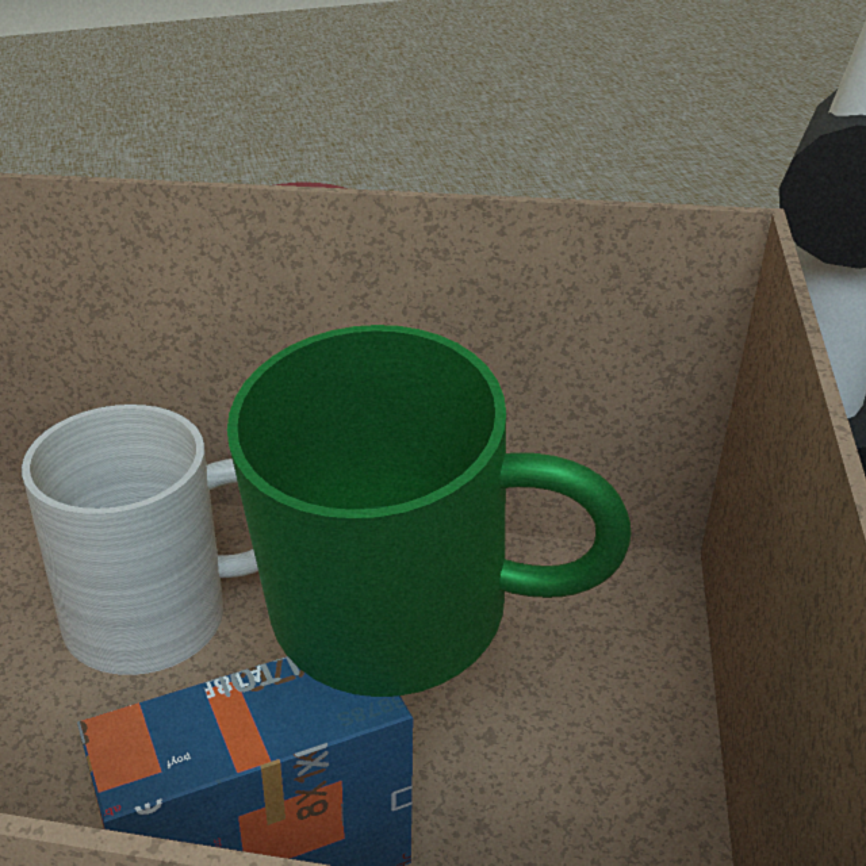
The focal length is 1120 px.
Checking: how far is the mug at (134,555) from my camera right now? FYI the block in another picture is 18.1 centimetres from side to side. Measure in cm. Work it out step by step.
Physical size ≈ 6.8 cm
Edge pixels: (44, 560), (212, 518)
Apparent size = sqrt((212 - 44)^2 + (560 - 518)^2) = 173 px
Distance from the camera = focal length * physical size / apparent size = 1120 * 6.8 / 173 = 44.0 cm
